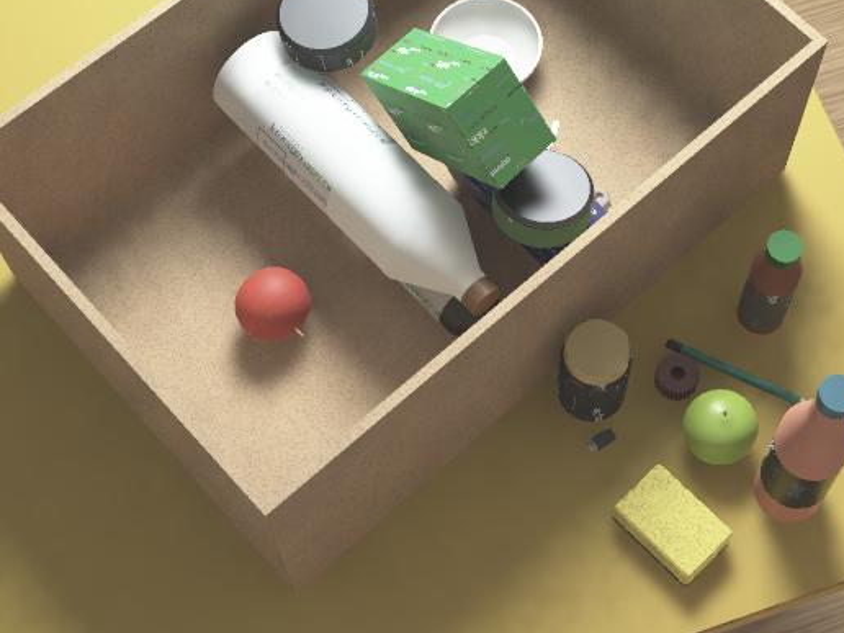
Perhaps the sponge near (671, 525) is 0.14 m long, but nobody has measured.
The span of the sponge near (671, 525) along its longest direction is 0.09 m.
